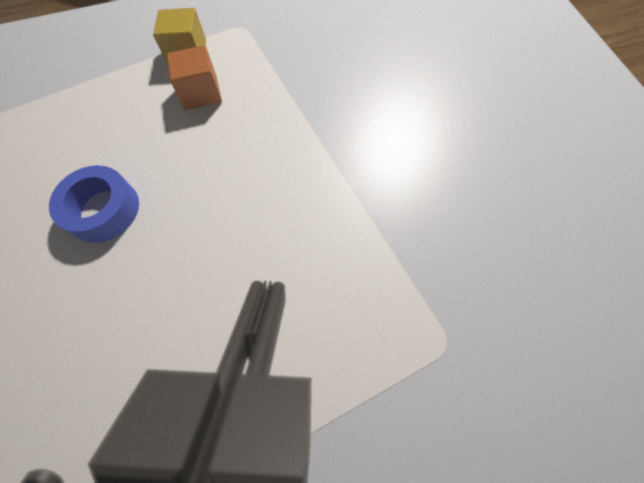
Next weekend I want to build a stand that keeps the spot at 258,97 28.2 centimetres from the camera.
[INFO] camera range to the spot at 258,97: 30.4 centimetres.
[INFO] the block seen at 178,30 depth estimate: 29.3 centimetres.
